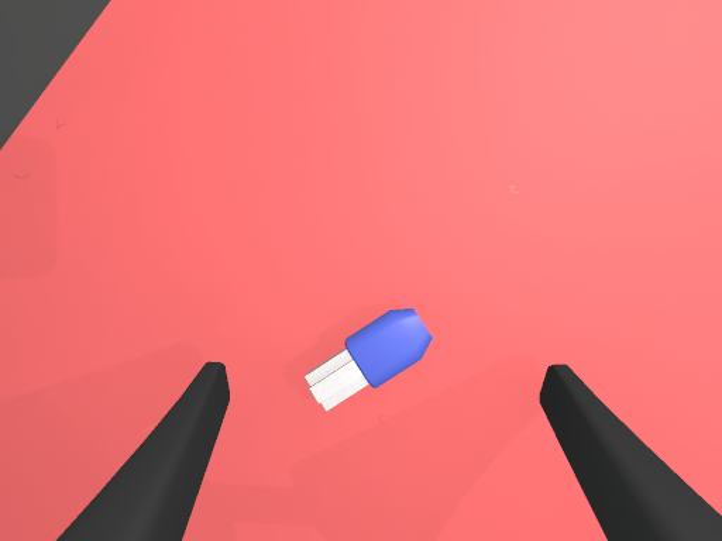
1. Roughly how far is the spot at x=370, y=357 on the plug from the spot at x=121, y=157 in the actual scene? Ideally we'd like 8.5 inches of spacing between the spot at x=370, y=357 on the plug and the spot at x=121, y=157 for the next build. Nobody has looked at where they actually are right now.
About 4 inches.
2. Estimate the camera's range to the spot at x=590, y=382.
The depth is 4.8 inches.
